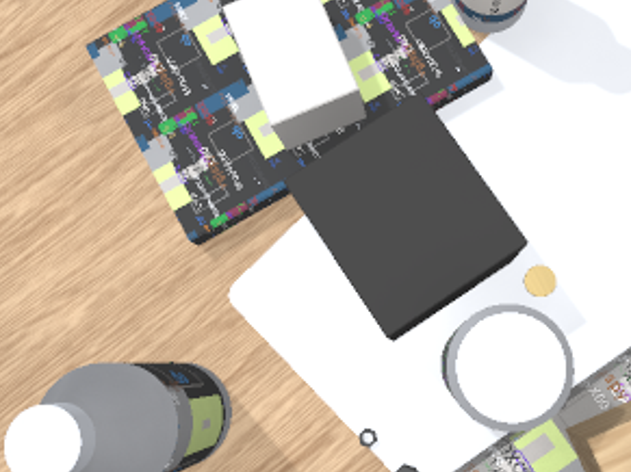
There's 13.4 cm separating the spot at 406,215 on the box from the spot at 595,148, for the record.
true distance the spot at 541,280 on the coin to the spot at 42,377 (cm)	27.7
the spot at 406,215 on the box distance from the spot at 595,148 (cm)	13.4
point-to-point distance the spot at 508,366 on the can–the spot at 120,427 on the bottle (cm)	14.8
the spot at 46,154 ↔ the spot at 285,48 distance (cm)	16.5
